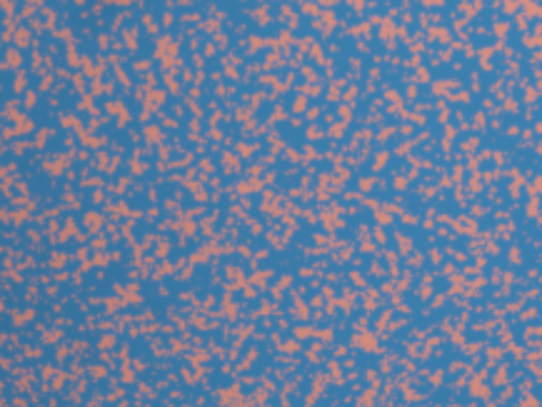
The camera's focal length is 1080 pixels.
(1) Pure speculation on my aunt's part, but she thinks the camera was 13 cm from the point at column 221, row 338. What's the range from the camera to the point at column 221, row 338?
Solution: 15.5 cm
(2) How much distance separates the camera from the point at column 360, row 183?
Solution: 14.8 cm
